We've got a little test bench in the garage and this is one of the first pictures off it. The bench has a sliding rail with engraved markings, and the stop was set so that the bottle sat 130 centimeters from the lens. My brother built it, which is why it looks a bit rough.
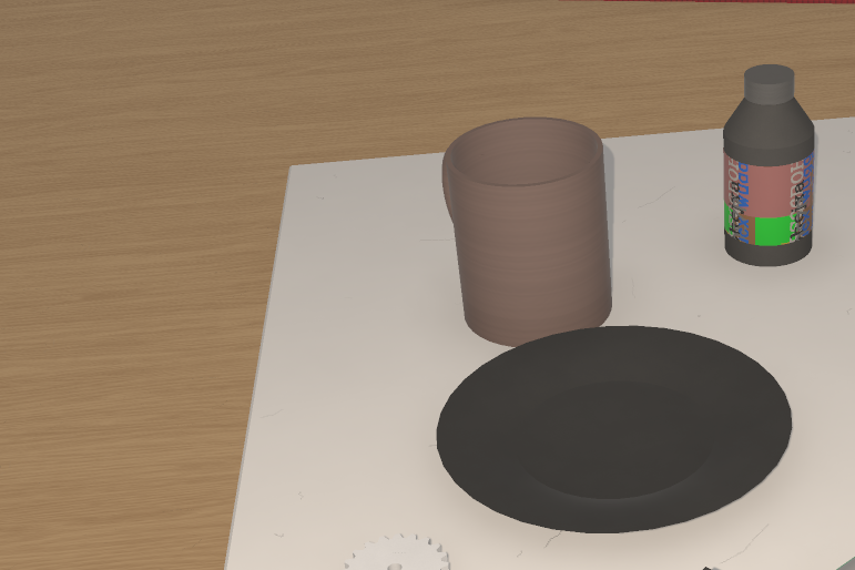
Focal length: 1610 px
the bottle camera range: 130 centimeters
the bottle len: 16.7 centimeters
